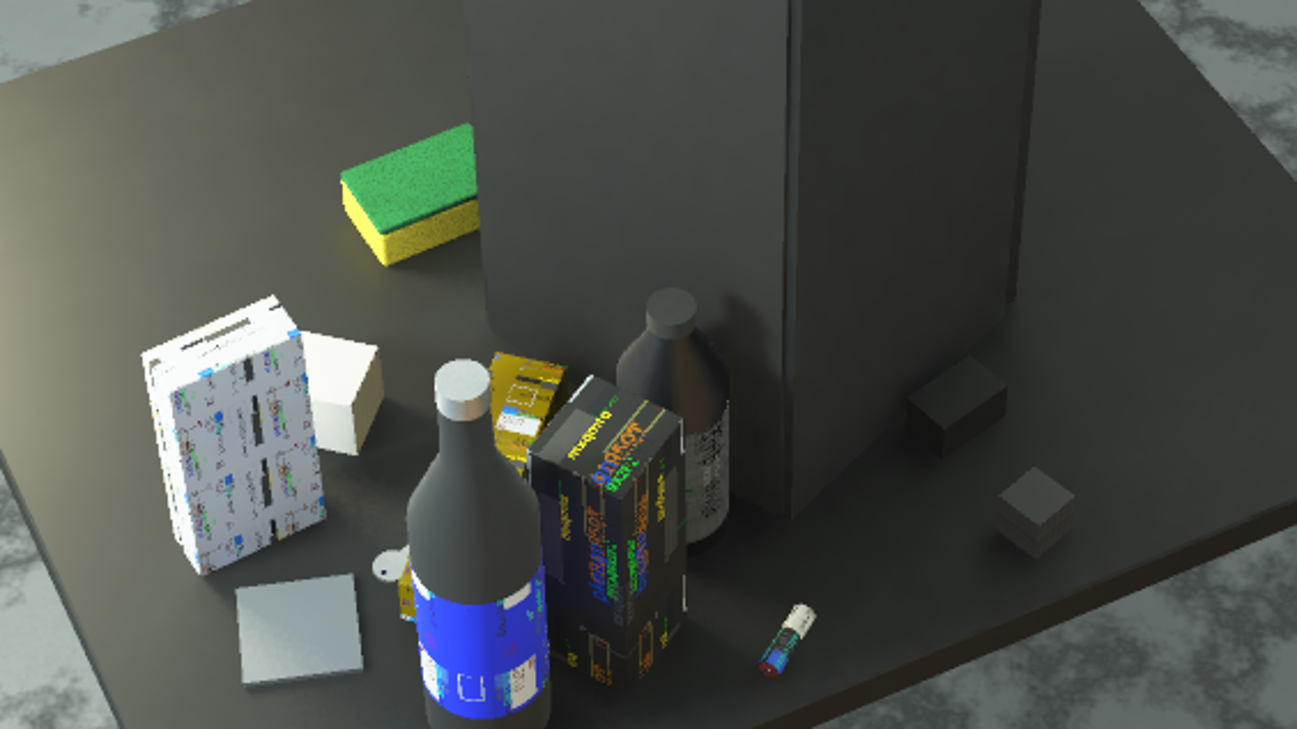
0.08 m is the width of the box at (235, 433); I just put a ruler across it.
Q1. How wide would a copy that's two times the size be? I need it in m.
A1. 0.16

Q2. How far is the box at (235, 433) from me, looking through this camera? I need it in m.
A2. 1.74

